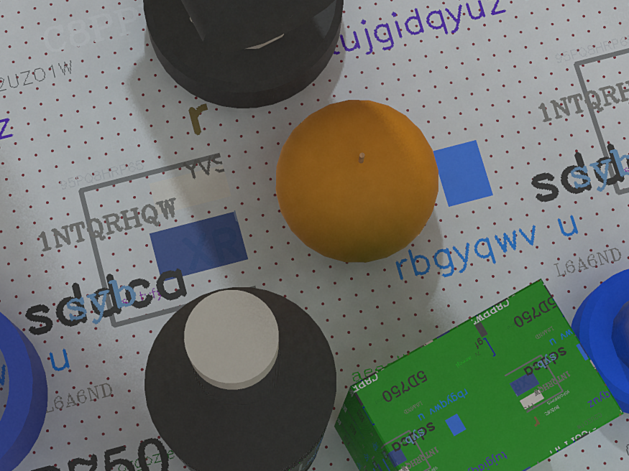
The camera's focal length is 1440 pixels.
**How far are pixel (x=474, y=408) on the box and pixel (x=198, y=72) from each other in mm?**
Taking depth into account, pixel (x=474, y=408) on the box and pixel (x=198, y=72) are 265 millimeters apart.

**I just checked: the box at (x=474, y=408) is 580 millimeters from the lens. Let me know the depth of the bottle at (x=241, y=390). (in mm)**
Measured from the camera, the bottle at (x=241, y=390) is 479 millimeters away.

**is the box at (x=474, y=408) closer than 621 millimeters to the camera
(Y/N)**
Y

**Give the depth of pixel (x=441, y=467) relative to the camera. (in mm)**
The z-distance from the camera to pixel (x=441, y=467) is 574 millimeters.

